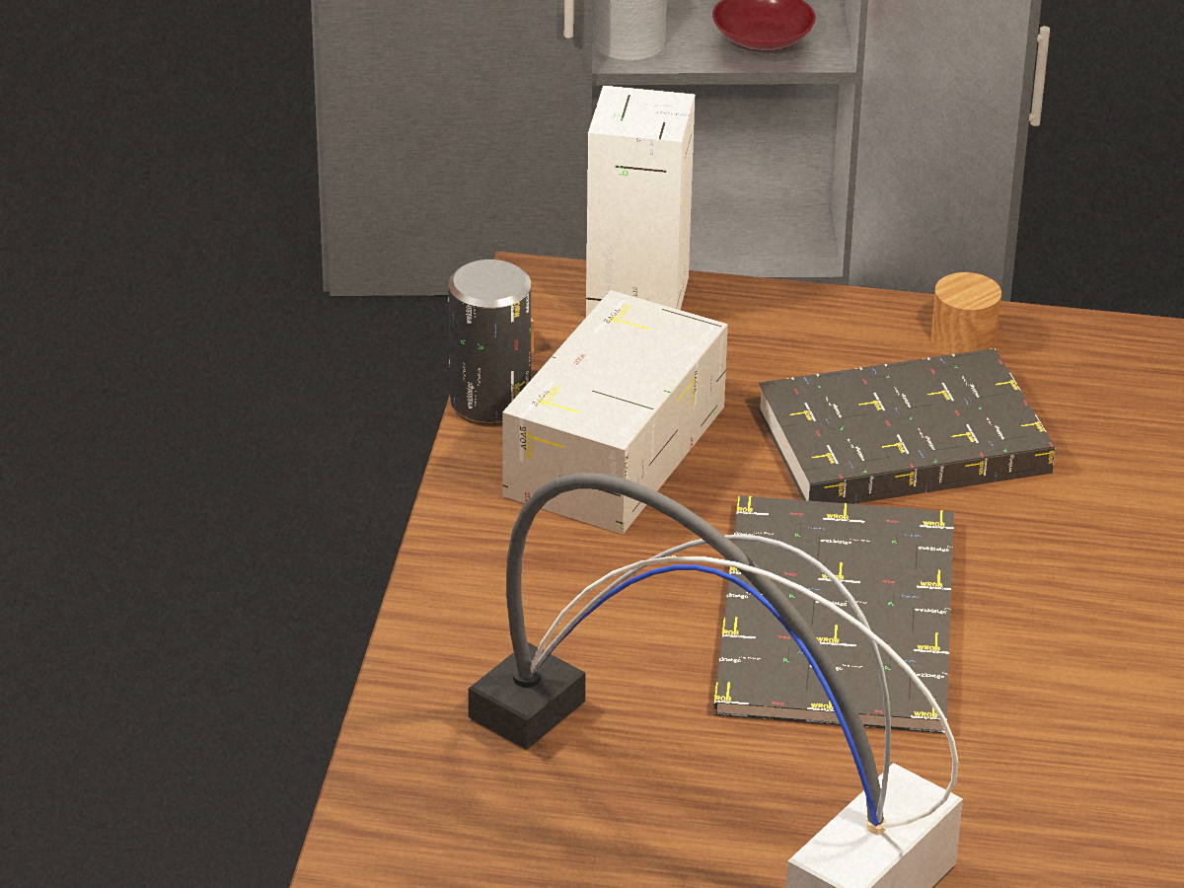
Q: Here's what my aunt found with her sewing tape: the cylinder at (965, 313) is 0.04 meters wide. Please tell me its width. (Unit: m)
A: 0.04 meters
